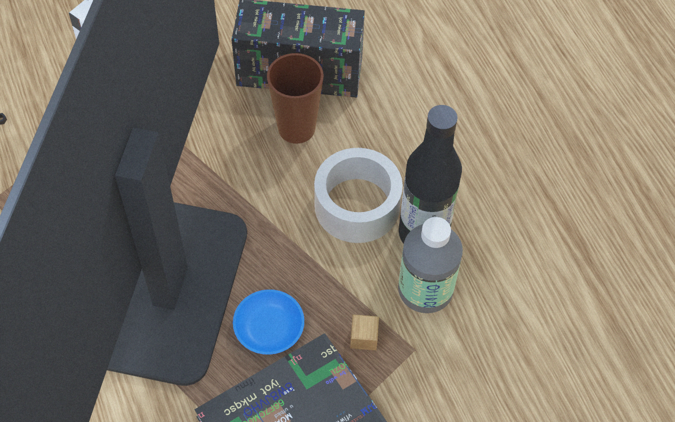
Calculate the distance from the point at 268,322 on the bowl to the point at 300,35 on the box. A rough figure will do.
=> About 14 in
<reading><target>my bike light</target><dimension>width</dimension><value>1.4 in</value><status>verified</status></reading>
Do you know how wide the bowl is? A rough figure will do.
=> About 3 in
